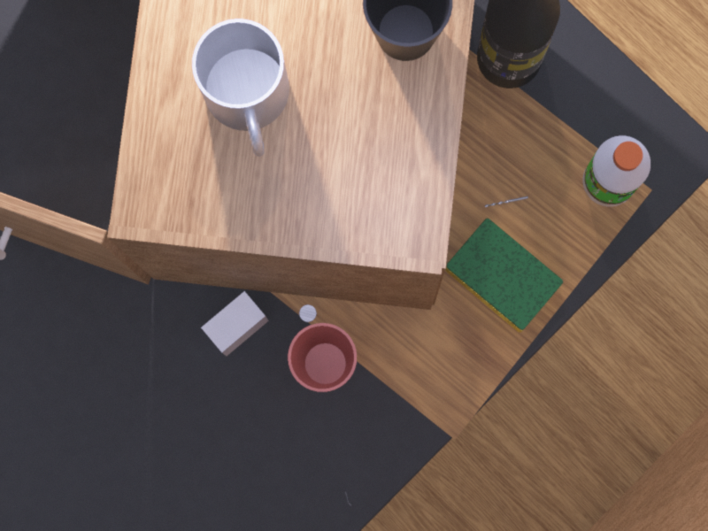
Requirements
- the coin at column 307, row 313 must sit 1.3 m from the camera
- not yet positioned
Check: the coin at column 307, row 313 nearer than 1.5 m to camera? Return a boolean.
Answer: false
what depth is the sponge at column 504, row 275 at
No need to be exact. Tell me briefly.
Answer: 1.8 m, roughly.
